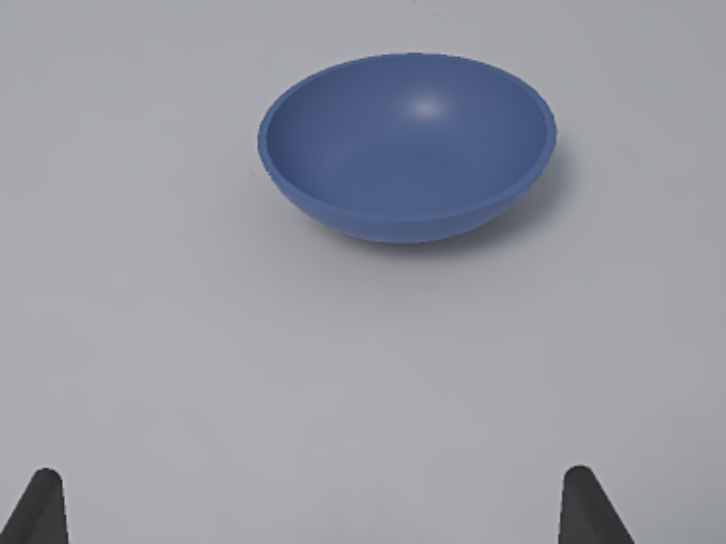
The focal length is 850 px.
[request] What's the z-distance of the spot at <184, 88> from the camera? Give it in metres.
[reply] 0.367 m
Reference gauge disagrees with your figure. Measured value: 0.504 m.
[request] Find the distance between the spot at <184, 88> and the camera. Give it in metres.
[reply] 0.504 m
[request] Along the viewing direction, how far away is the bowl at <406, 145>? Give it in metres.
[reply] 0.44 m
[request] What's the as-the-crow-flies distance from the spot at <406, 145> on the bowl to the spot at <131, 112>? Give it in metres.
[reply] 0.167 m
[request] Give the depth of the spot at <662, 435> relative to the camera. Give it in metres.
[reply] 0.313 m
